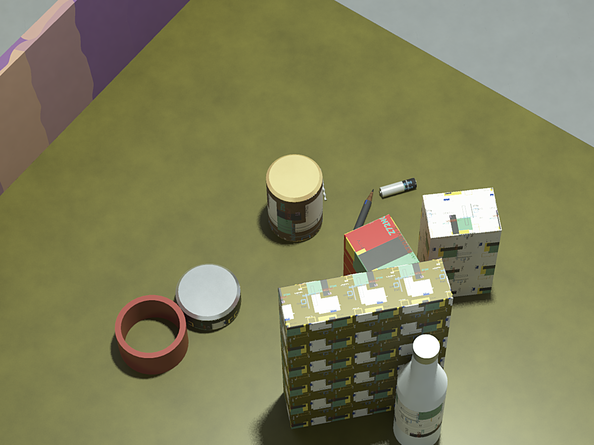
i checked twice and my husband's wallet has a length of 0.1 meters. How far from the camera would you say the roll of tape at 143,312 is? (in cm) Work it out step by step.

Actual size ≈ 8.9 cm
Edges: (117, 340), (186, 329)
Size in the image = √((186 - 117)² + (340 - 329)²) = 70 px
Focal length ≈ 1650 px
Depth = focal length · actual size / size in the image = 1650 · 8.9 / 70 = 209.8 cm
